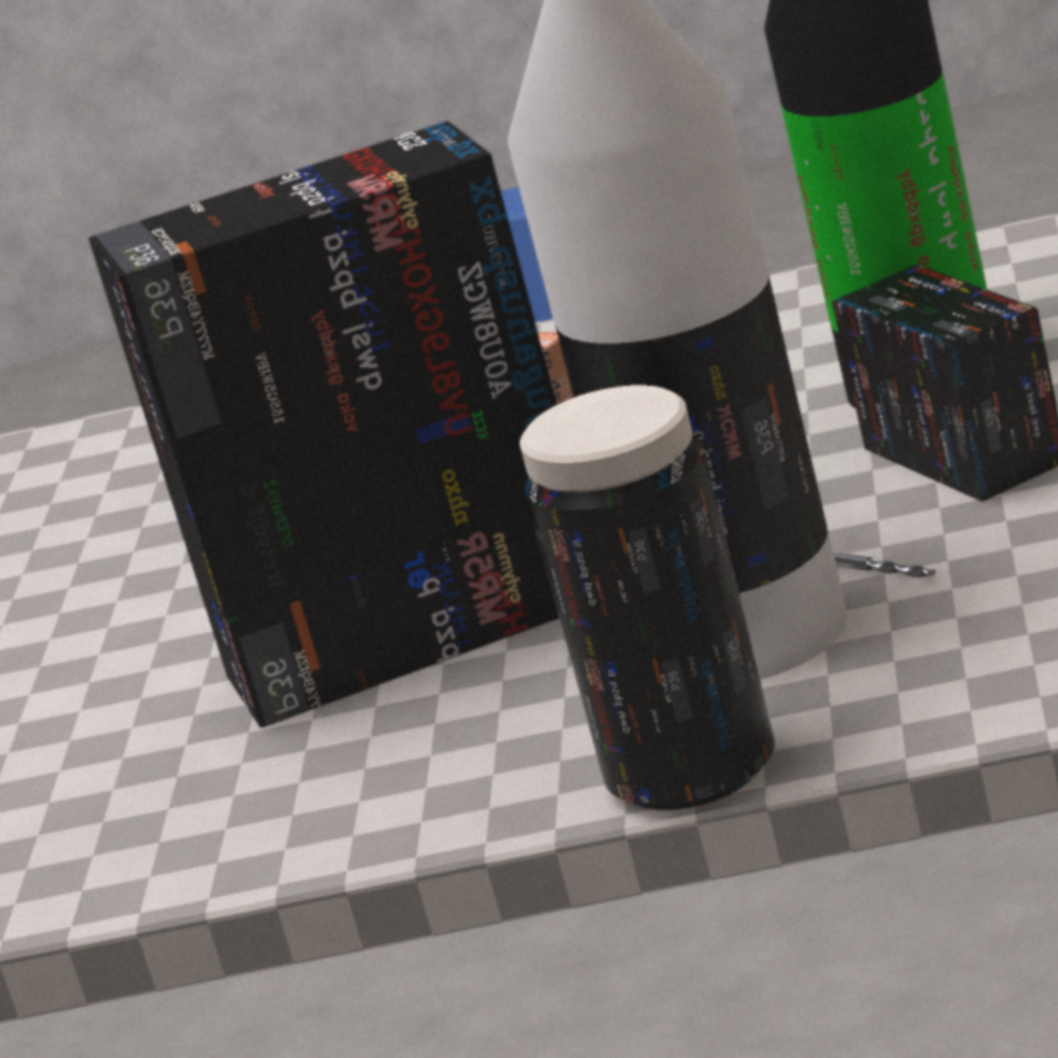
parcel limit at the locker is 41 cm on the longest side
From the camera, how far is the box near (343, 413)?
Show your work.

Physical size ≈ 16.4 cm
Edge pixels: (167, 483), (545, 364)
Size in pixels = √((545 - 167)² + (483 - 364)²) = 396 px
Focal length ≈ 3570 px
Distance from the camera = focal length · physical size / size in pixels = 3570 · 16.4 / 396 = 147.8 cm
